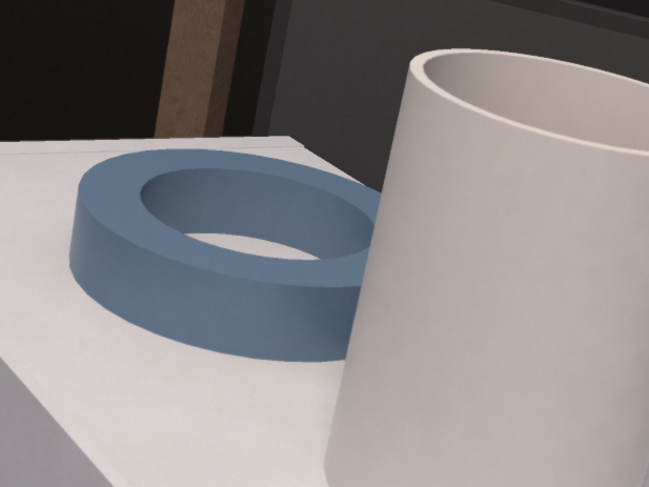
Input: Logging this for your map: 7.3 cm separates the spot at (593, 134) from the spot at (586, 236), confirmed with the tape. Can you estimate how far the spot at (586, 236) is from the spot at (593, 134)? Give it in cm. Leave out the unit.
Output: 7.3
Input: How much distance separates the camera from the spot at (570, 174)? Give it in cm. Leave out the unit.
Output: 28.2
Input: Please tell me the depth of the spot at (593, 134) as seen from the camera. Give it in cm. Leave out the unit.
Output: 35.3
